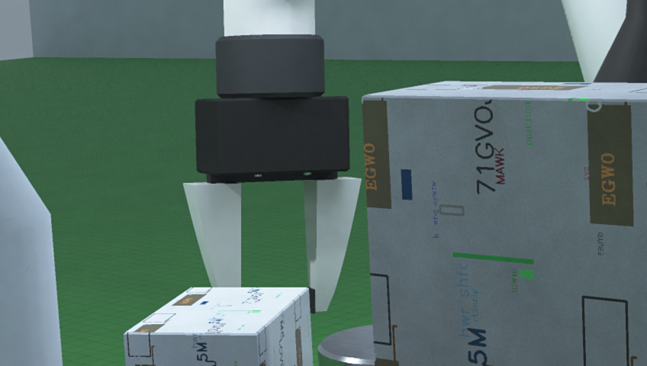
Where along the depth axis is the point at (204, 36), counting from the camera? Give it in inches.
The camera is 207.6 inches from the point at (204, 36).
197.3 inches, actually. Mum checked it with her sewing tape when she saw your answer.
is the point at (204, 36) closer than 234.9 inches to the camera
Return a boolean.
true
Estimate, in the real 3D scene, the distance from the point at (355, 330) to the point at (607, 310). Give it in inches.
It comes to 12.1 inches.
